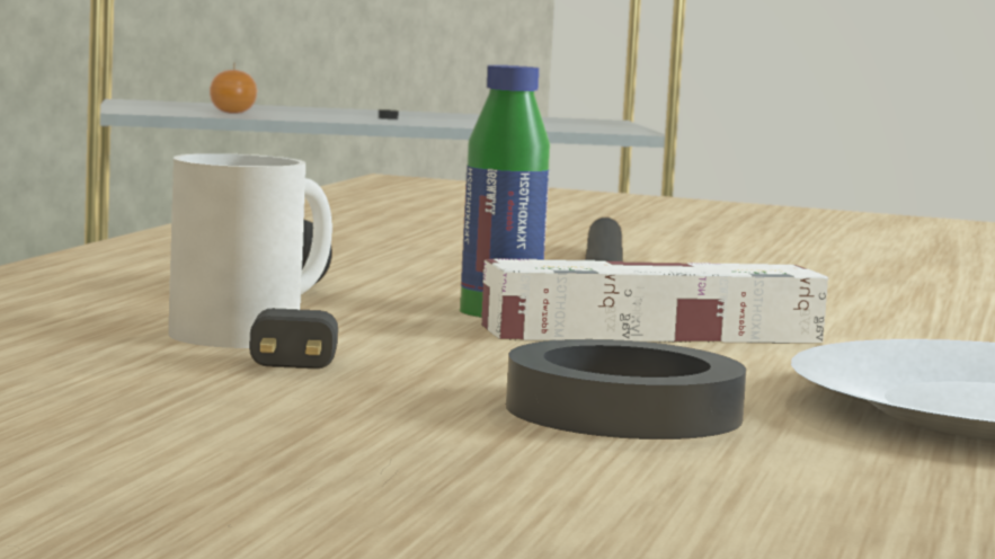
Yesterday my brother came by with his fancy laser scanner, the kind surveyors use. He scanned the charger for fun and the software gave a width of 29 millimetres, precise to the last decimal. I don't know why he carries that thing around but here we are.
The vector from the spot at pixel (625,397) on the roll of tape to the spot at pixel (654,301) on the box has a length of 247 millimetres.
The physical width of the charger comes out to 29 millimetres.
